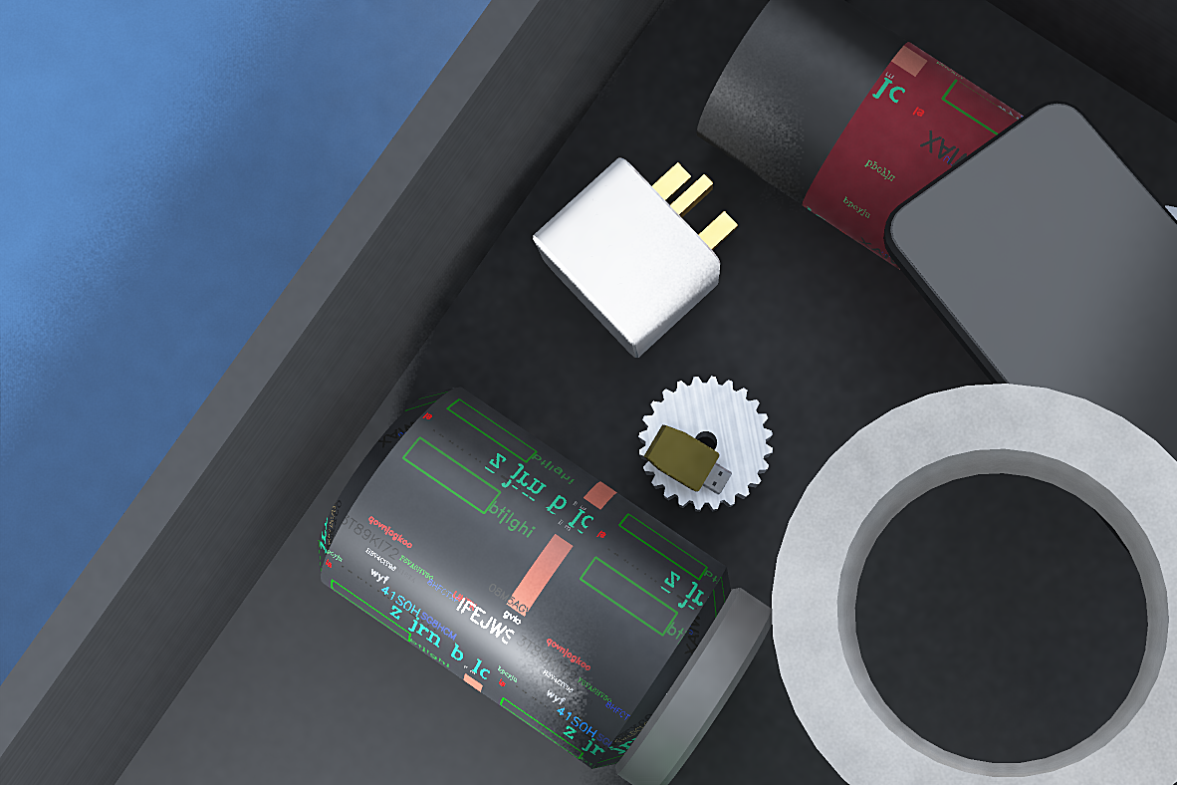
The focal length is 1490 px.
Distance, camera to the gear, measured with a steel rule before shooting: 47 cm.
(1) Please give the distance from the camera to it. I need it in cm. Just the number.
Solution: 47
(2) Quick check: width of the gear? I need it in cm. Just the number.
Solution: 3.9
